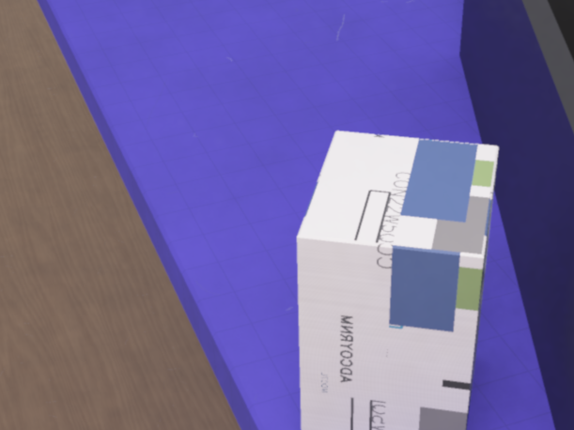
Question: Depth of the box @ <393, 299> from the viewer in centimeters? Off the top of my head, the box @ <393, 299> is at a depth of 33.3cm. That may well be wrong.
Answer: Approximately 39.6 cm.

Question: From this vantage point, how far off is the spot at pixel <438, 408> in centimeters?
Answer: It's roughly 42.1 cm from the lens.

